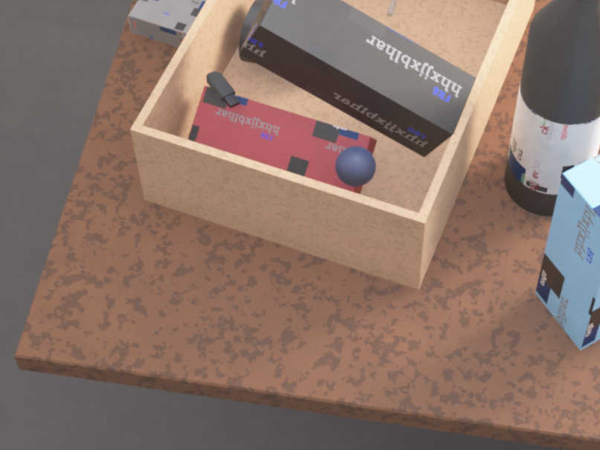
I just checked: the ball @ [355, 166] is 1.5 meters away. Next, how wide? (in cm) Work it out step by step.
Distance ~ 150.0 cm (from the question)
Endpoints: (335, 166), (375, 166)
Size in the image = 375 - 335 = 40 px
Focal length ~ 1390 px
Physical size = distance * size in the image / focal length = 150.0 * 40 / 1390 = 4.3 cm
